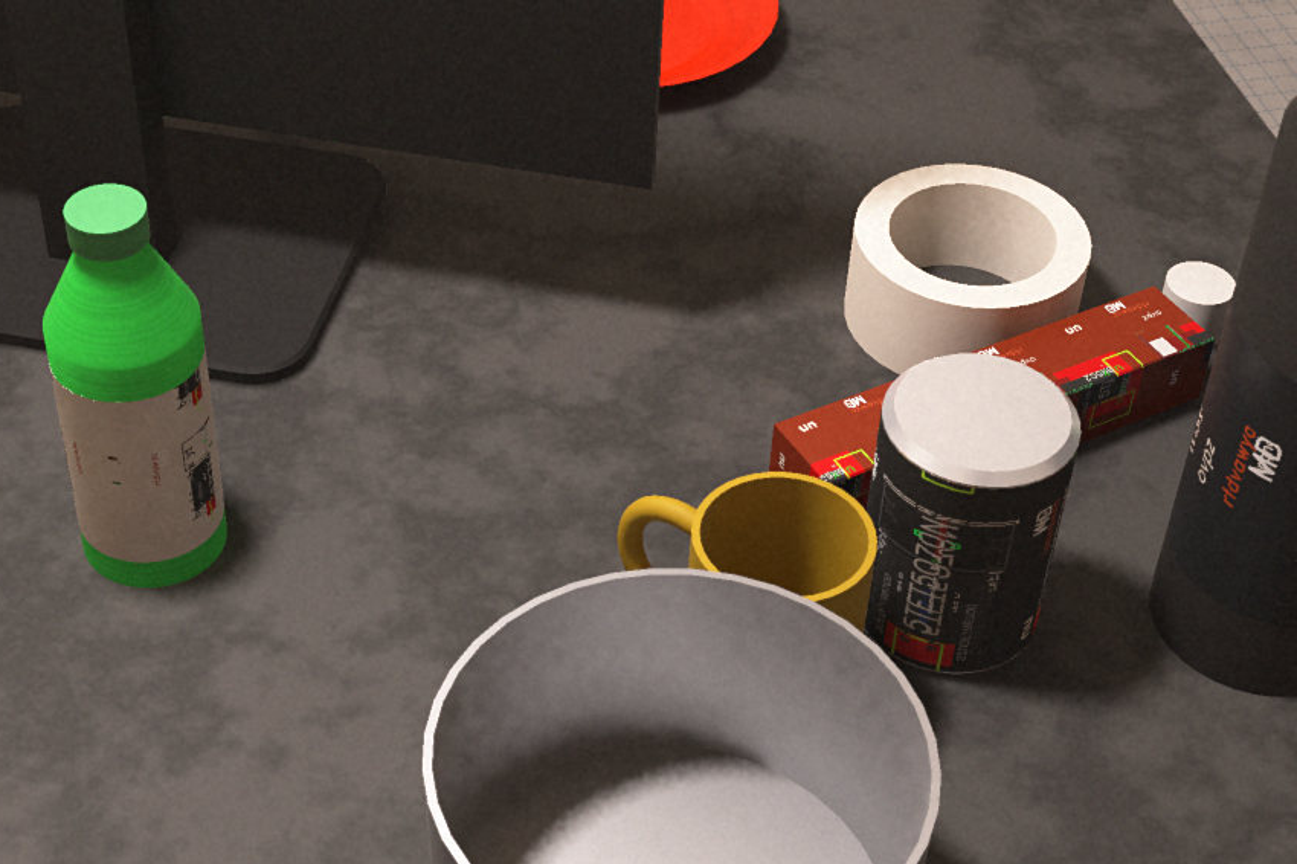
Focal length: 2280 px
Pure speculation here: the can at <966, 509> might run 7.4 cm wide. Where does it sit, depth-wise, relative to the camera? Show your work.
Actual size ≈ 7.2 cm
Edges: (869, 494), (1057, 532)
Size in pixels = sqrt((1057 - 869)^2 + (532 - 494)^2) = 192 px
Distance from the camera = focal length * actual size / size in pixels = 2280 * 7.2 / 192 = 85.5 cm
